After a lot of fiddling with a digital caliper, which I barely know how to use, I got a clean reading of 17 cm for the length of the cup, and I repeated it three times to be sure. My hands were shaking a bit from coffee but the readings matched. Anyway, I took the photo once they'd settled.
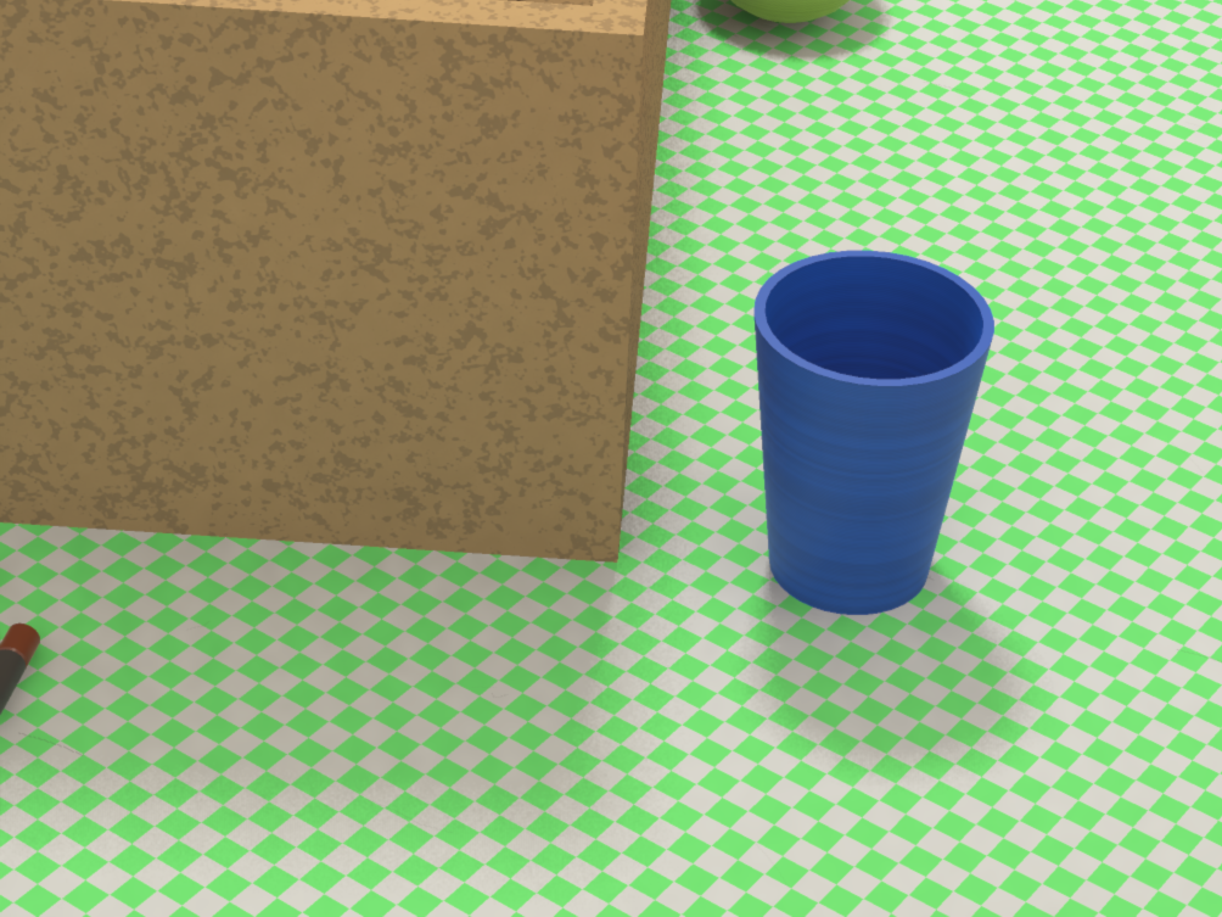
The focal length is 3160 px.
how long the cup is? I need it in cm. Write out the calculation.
True span: about 17.0 cm (as stated)
No estimate is needed, so the answer is 17.0 cm.
